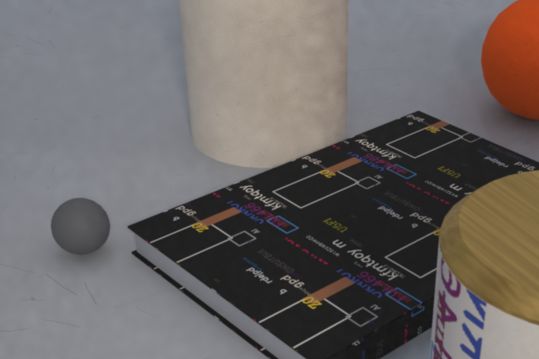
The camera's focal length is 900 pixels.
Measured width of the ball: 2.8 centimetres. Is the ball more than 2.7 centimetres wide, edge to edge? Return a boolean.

true

